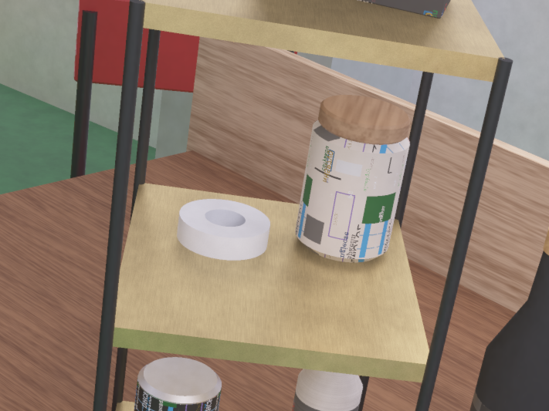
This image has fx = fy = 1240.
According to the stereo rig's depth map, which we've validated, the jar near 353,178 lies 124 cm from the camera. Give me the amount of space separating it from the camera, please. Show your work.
Distance from the camera ~ 124.0 cm, as given
Answer: 124.0 cm
